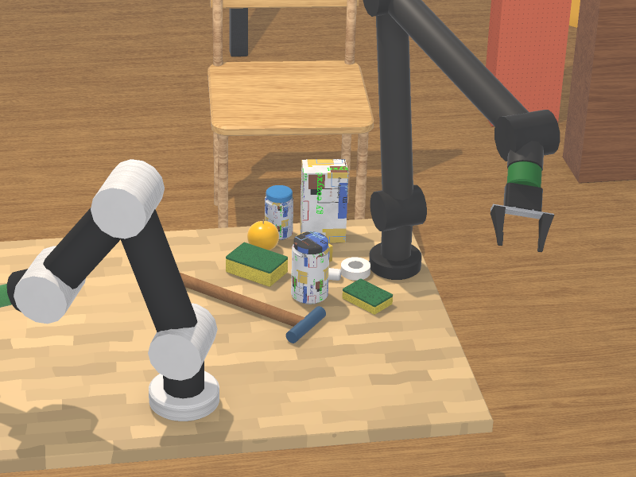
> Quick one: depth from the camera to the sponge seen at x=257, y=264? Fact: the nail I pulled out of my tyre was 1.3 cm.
347 cm
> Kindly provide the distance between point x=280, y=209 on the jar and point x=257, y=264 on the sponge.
17 cm
